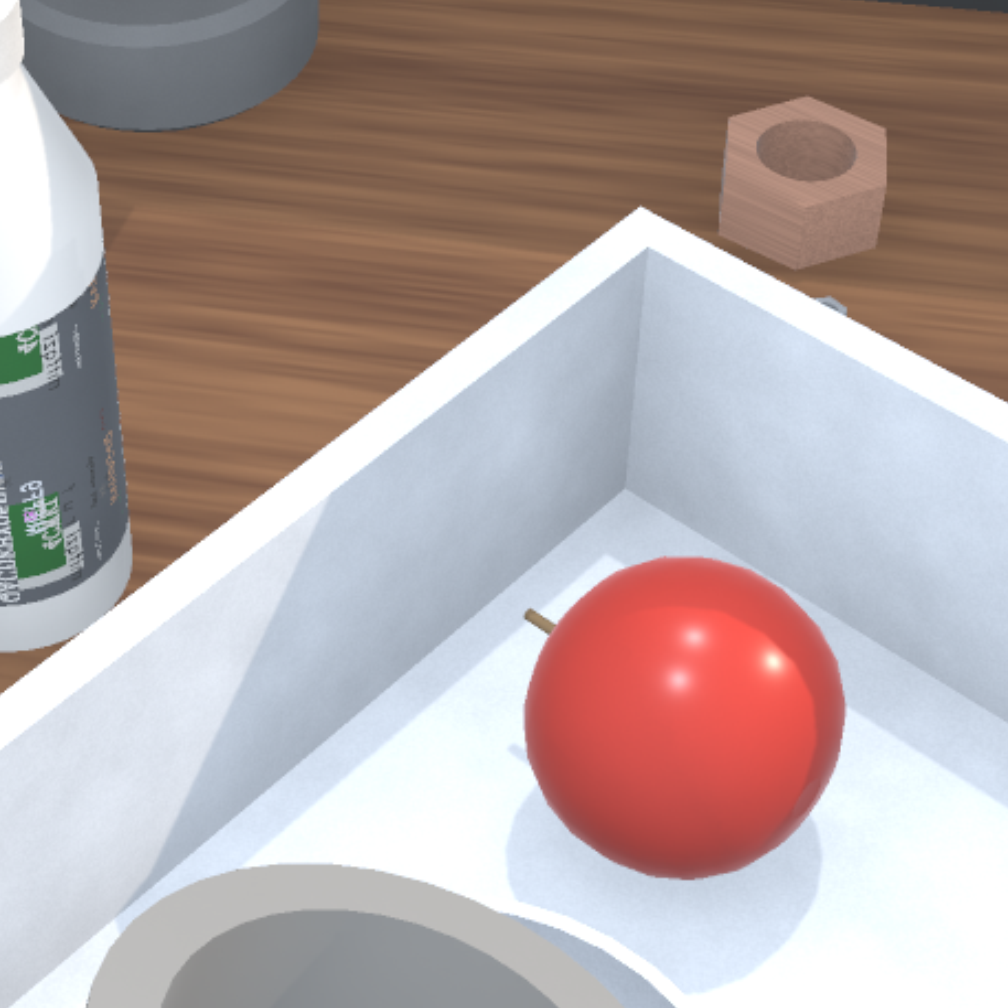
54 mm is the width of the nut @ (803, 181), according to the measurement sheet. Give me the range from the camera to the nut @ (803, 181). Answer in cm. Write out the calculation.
Real size ≈ 5.4 cm (from the question)
Edge pixels: (722, 177), (884, 189)
Size in the image = √((884 − 722)² + (189 − 177)²) = 162 px
Focal length ≈ 2600 px
Distance from the camera = focal length × real size ÷ size in the image = 2600 × 5.4 ÷ 162 = 86.7 cm
